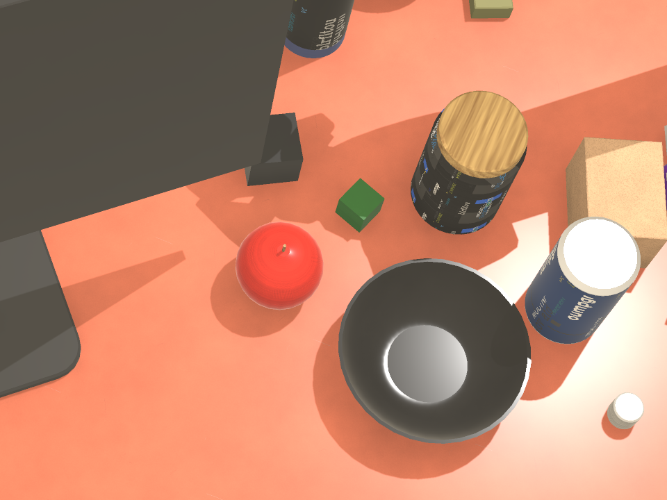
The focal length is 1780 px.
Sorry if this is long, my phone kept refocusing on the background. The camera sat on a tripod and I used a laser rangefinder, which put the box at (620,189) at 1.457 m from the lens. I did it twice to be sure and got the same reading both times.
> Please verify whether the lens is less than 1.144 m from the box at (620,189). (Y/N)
N
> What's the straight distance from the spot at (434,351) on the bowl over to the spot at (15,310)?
0.339 m
